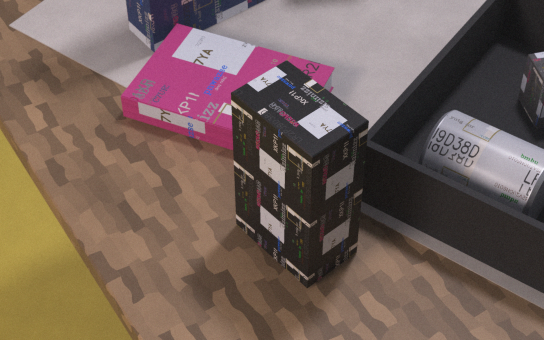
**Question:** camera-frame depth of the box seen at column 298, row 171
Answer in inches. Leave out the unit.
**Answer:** 32.1

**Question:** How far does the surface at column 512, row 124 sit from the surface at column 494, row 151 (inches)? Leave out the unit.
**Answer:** 5.4

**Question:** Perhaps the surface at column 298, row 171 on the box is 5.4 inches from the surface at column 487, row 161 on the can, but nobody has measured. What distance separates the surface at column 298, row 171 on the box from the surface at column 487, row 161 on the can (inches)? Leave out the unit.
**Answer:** 7.8

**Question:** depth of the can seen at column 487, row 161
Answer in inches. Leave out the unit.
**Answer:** 36

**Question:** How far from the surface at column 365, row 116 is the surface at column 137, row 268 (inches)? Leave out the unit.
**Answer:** 11.4

